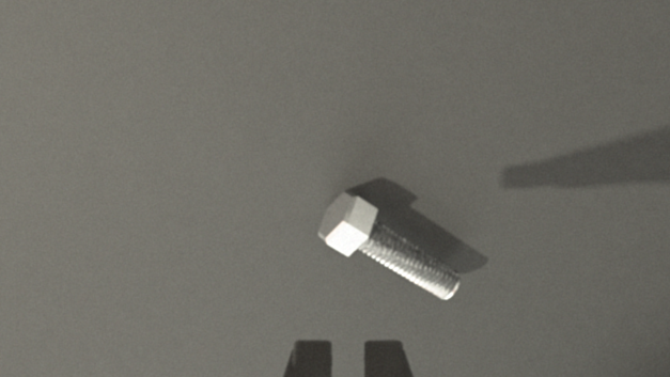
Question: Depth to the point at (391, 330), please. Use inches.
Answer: 8.3 in

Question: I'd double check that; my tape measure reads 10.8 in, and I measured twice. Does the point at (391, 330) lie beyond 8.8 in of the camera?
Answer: yes

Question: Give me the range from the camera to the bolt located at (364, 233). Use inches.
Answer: 8.5 in

